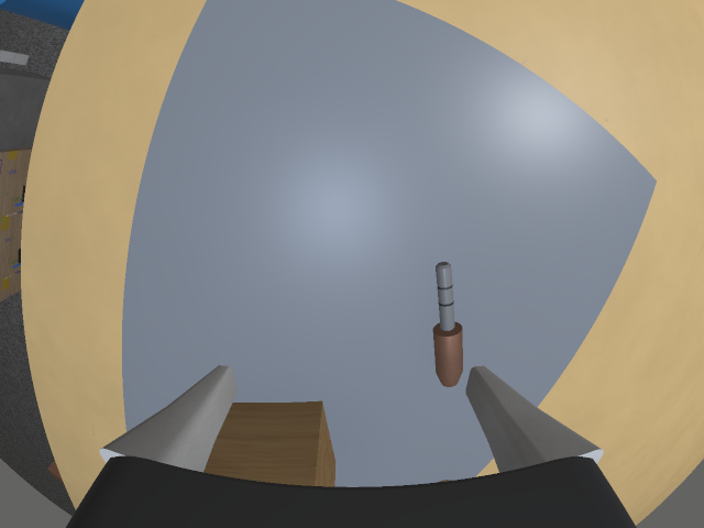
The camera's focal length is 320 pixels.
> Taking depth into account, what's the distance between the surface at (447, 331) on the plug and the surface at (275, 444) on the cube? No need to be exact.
Roughly 9 cm.
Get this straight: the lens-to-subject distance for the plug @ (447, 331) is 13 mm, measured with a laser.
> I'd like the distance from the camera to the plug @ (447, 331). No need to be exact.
13 mm can't be right. It looks like about 13 cm.
